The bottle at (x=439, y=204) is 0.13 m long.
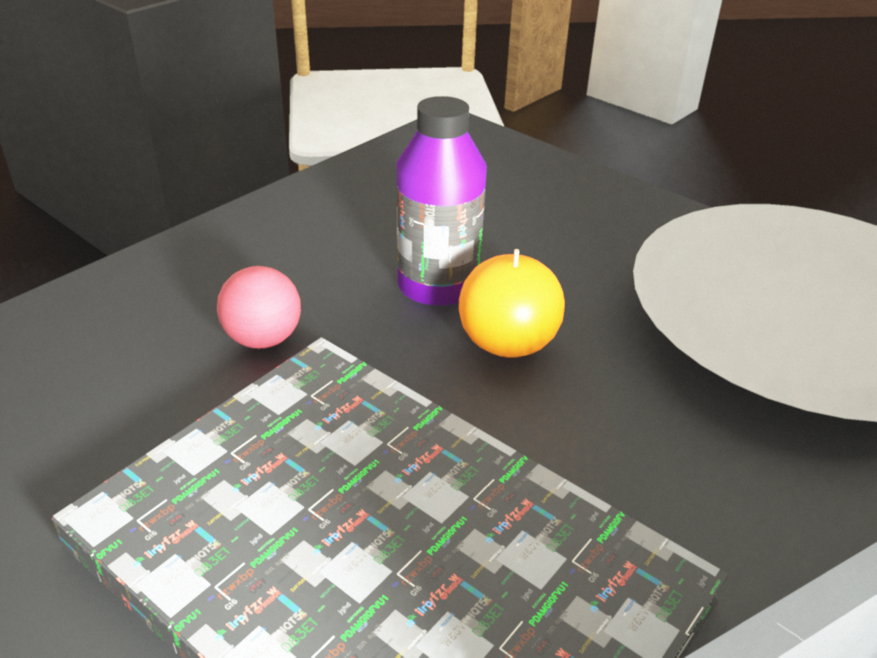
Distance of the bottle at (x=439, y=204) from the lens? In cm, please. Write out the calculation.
Actual size: about 13.0 cm (as stated)
Endpoints: (441, 96), (441, 305)
Apparent size = 305 - 96 = 209 px
Focal length: about 850 px
Depth = focal length * actual size / apparent size = 850 * 13.0 / 209 = 52.9 cm
